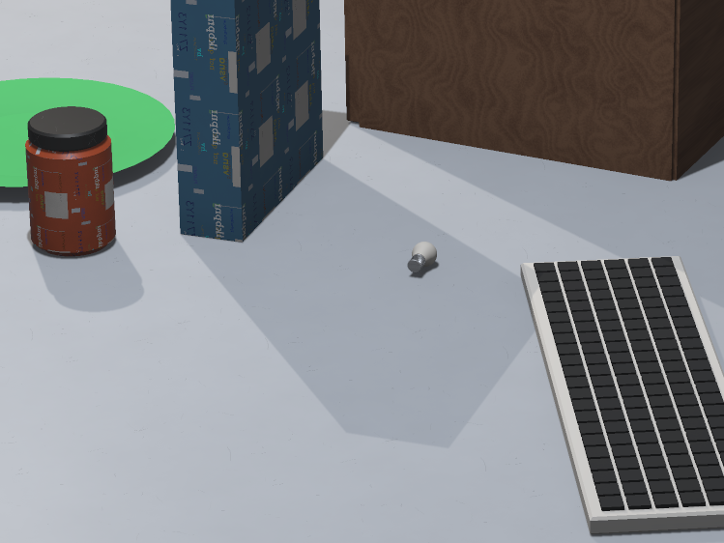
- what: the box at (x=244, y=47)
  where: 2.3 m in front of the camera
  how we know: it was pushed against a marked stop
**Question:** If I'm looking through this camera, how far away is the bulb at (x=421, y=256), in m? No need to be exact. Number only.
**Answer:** 2.3

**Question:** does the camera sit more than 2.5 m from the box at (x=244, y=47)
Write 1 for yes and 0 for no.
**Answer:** 0

